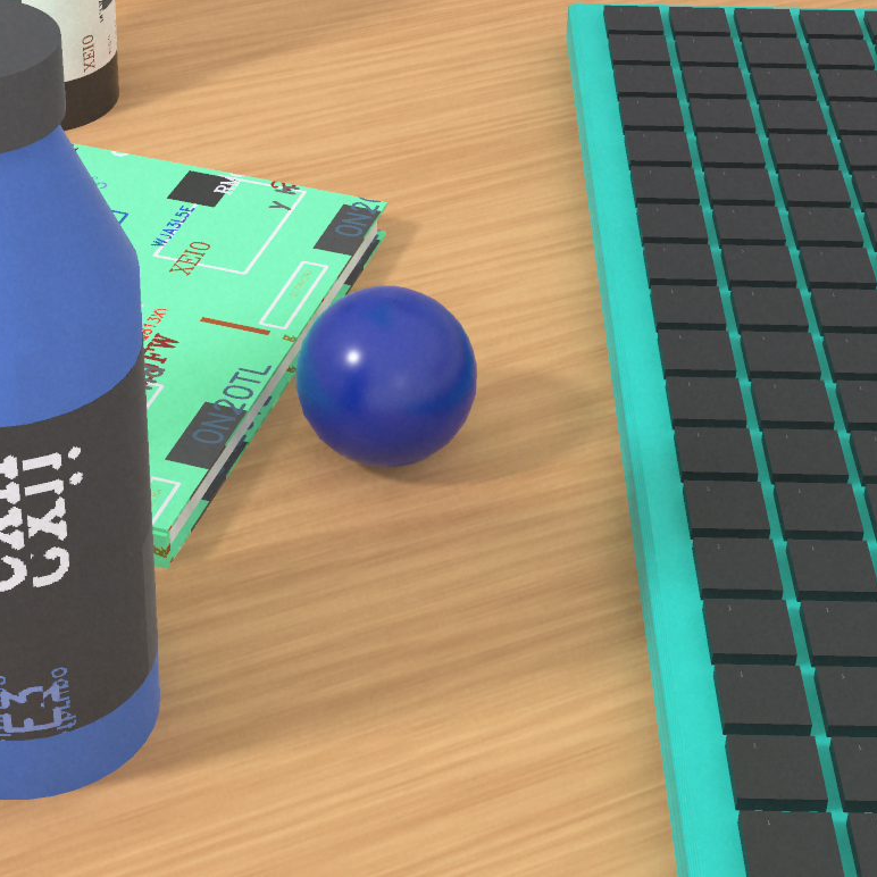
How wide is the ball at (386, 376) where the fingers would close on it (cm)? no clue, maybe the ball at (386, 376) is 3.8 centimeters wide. 3.9 centimeters
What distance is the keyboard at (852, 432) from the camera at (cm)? 48.8 centimeters
